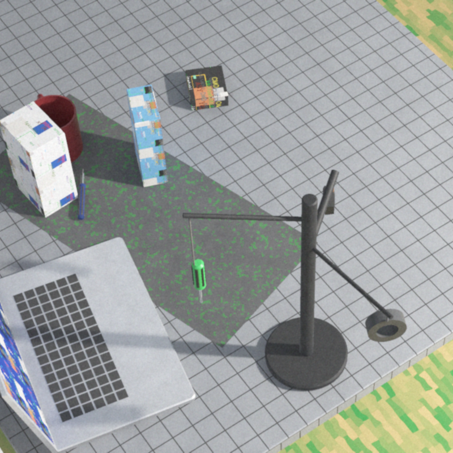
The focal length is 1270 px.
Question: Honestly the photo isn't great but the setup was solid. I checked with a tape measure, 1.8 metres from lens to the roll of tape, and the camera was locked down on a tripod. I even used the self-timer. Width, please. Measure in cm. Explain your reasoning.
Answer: Distance from the camera = 180.0 cm (as stated)
Edge pixels: (367, 330), (405, 320)
Apparent size = sqrt((405 - 367)^2 + (330 - 320)^2) = 39 px
Real size = distance from the camera * apparent size / focal length = 180.0 * 39 / 1270 = 5.5 cm
